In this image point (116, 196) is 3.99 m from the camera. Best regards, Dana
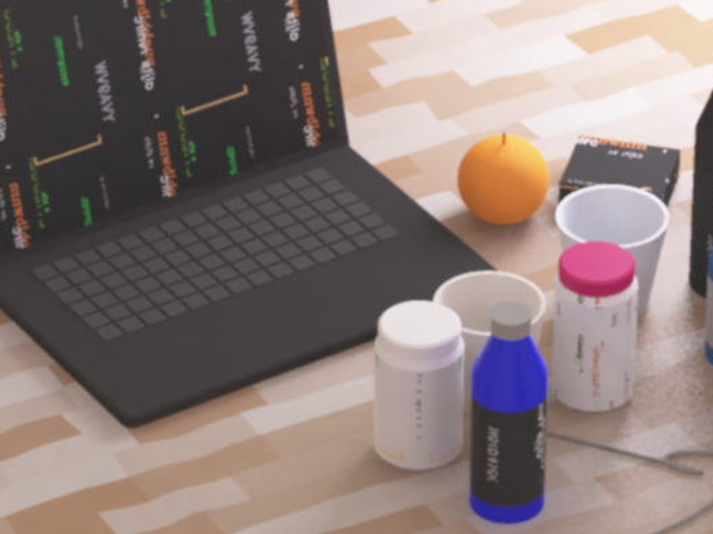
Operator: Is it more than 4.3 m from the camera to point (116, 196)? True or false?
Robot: False.
